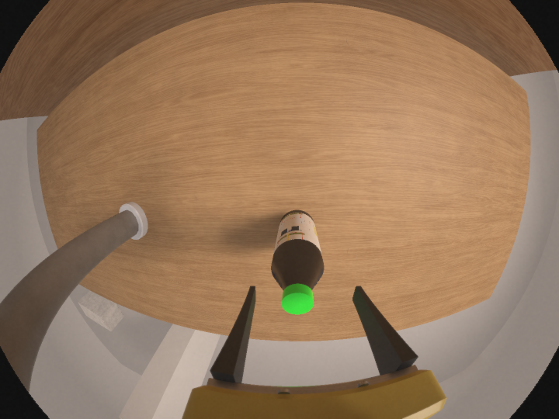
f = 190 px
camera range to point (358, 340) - 135.1 centimeters
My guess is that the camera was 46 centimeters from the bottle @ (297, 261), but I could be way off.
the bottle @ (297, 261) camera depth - 19.5 centimeters
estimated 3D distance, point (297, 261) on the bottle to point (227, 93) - 28.7 centimeters
